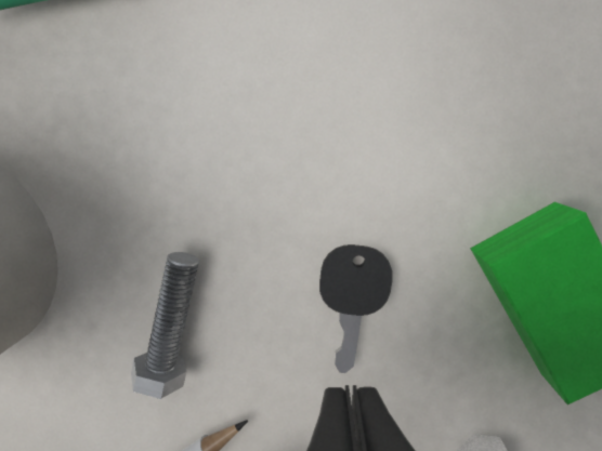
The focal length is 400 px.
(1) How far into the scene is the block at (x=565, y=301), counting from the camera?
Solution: Estimated at 11.1 centimeters.
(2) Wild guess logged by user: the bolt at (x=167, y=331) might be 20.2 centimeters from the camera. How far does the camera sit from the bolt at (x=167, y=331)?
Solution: Looks like 12.6 centimeters.
